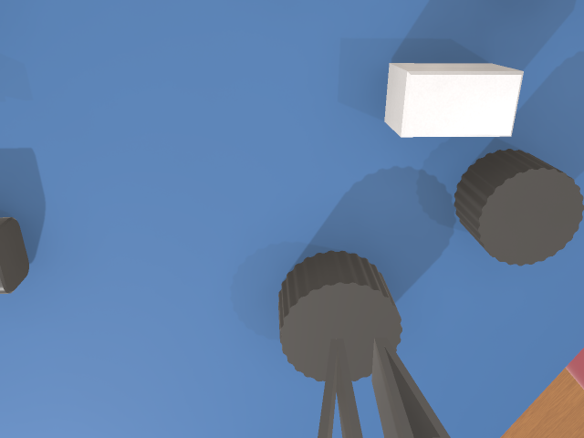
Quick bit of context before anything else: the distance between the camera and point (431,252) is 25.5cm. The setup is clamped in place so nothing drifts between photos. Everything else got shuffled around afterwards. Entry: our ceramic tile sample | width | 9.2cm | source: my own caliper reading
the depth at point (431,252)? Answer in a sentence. The camera is separated from point (431,252) by 25.5cm.
